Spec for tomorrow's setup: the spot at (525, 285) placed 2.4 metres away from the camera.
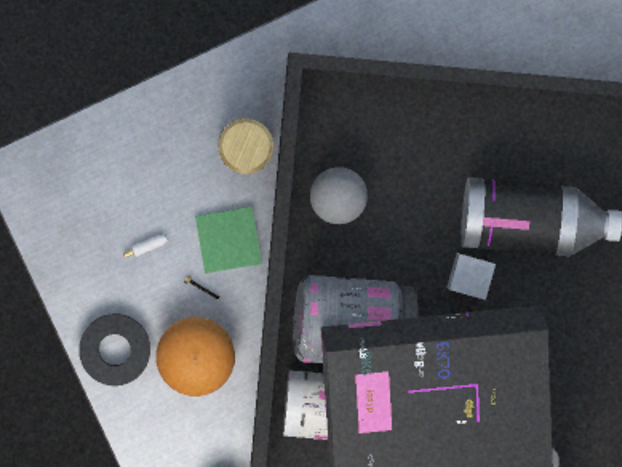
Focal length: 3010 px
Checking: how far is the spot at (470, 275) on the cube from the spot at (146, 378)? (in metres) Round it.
0.3 metres
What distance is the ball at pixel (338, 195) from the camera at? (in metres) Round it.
2.9 metres
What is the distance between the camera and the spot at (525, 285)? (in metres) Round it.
3 metres
